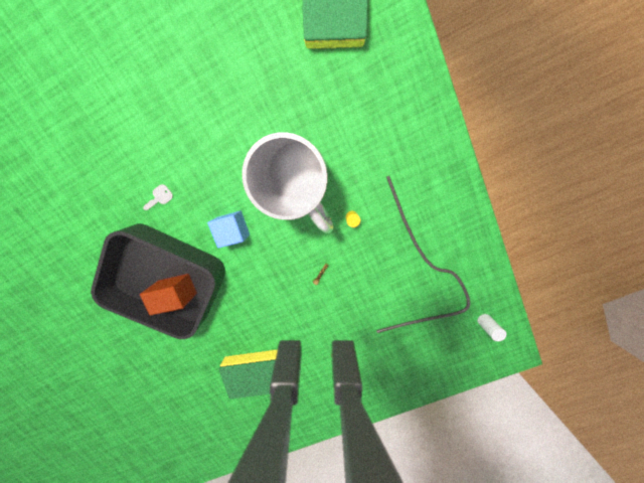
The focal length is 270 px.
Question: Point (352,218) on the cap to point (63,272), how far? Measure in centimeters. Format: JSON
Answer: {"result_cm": 41.8}

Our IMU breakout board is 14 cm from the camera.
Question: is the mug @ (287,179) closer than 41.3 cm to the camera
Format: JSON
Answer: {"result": true}

